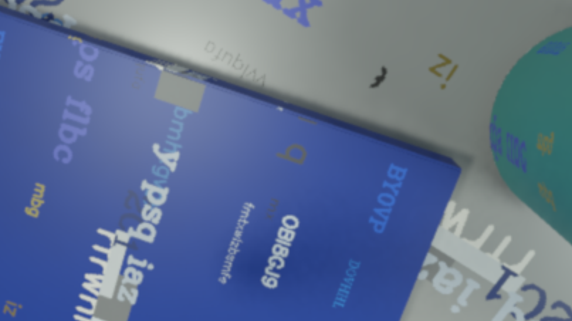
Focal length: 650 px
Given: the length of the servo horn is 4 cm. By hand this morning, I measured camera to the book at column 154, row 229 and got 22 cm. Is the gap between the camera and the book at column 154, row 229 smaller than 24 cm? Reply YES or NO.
YES
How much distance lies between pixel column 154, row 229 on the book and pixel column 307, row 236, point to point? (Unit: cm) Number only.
5
